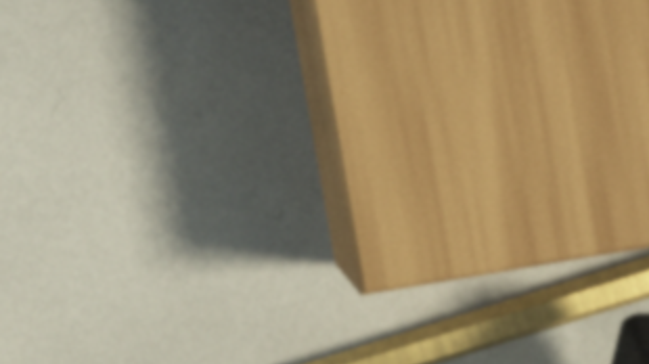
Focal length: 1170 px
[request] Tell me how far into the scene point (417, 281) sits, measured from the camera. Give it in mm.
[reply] 110
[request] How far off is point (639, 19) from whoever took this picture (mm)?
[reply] 111
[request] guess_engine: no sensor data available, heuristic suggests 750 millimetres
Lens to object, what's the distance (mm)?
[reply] 111
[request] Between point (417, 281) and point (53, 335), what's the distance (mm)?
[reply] 50
